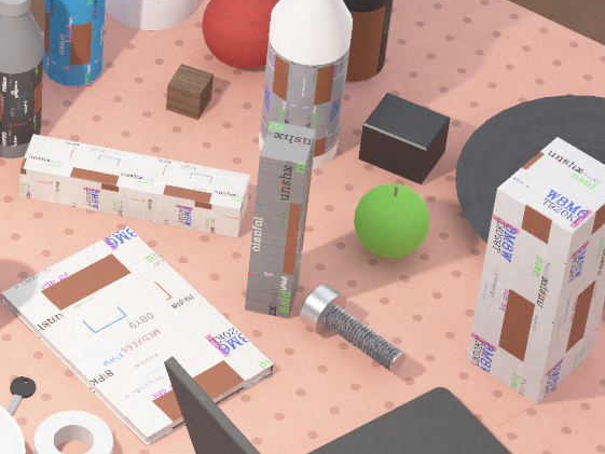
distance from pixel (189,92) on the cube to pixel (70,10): 0.13 m
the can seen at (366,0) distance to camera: 2.47 m
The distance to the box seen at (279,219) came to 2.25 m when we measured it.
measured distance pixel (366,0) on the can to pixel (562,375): 0.39 m
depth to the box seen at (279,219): 2.25 m
